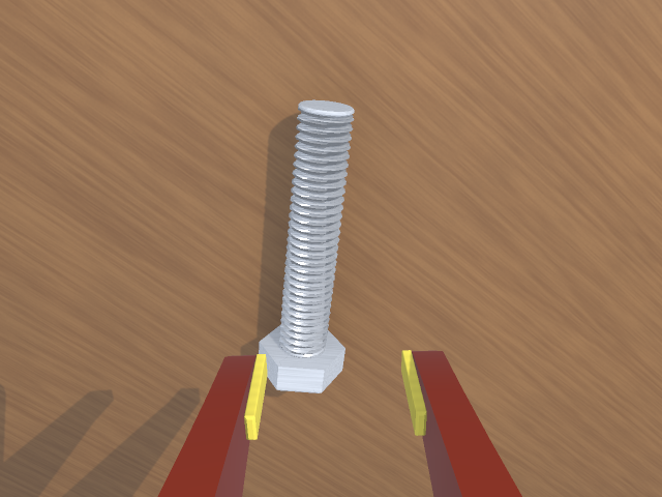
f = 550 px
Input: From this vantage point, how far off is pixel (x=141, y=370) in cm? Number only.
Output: 25.2
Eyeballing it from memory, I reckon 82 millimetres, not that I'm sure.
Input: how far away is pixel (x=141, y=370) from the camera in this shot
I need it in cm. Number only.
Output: 25.2
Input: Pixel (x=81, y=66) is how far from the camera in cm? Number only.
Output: 19.5
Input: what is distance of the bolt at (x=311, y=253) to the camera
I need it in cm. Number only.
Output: 20.2
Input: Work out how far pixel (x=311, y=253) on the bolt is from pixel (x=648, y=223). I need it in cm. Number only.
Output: 13.9
